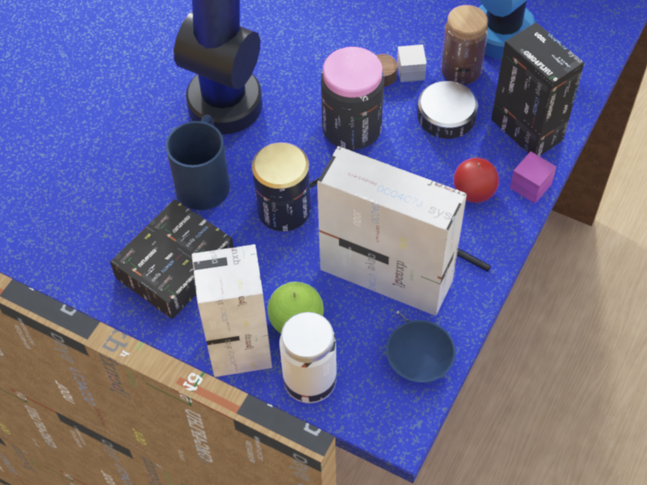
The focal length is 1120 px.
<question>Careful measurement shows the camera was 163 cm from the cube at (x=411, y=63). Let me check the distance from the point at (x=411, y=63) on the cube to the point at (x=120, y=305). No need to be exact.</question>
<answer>Approximately 55 cm.</answer>
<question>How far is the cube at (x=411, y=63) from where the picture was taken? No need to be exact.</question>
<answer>163 cm.</answer>
